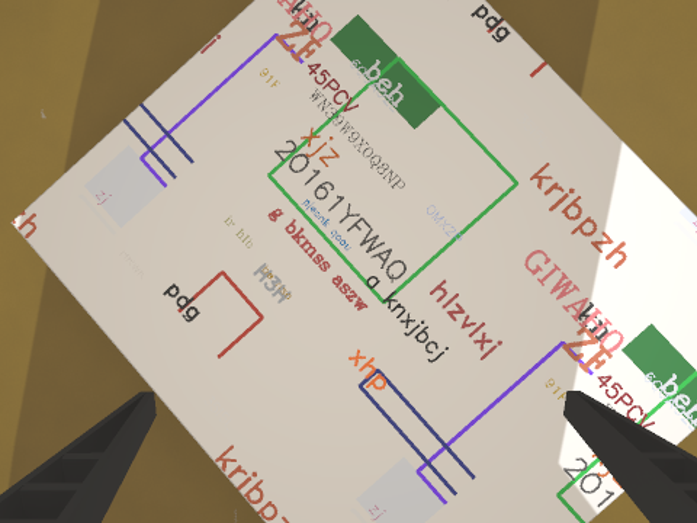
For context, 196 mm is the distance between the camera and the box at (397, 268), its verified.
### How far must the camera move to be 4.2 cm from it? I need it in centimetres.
15.4

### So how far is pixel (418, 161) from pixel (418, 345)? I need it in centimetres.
7.4

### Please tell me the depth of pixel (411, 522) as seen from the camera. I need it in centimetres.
19.2

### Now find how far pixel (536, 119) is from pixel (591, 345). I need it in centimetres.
9.2

